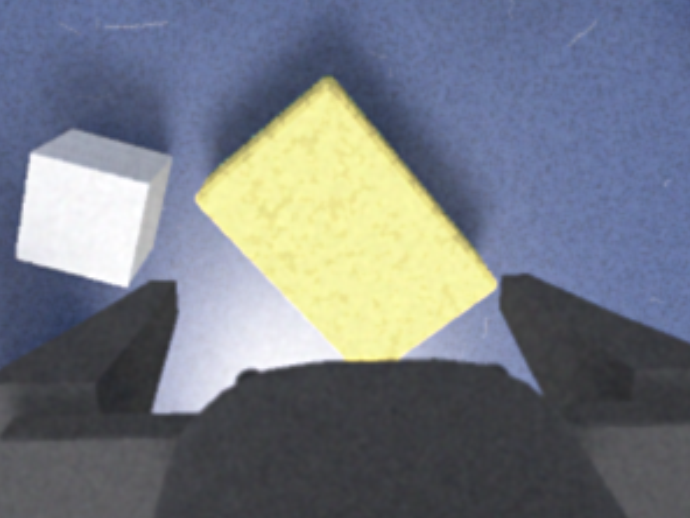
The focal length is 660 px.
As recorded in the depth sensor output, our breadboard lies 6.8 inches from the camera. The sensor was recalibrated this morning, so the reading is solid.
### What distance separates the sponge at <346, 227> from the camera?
The depth is 8.5 inches.

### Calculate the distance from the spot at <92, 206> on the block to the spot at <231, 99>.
Approximately 2.4 inches.

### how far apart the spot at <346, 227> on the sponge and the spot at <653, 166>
My estimate is 4.6 inches.

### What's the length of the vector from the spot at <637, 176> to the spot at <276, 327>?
roughly 5.8 inches

